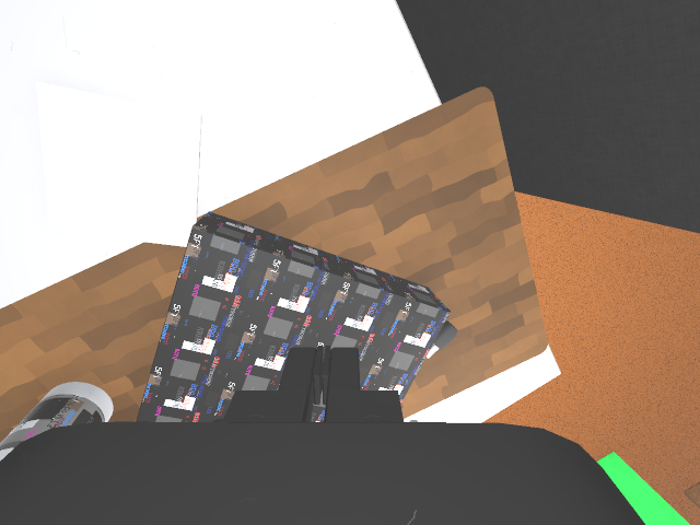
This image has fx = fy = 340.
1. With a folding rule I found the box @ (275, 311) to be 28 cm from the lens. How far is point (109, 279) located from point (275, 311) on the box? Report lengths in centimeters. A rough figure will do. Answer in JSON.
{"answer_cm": 16}
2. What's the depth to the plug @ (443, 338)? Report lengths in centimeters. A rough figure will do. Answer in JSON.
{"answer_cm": 37}
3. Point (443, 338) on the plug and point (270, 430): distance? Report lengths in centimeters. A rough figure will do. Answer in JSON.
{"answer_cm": 33}
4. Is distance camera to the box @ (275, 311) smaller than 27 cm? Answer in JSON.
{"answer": false}
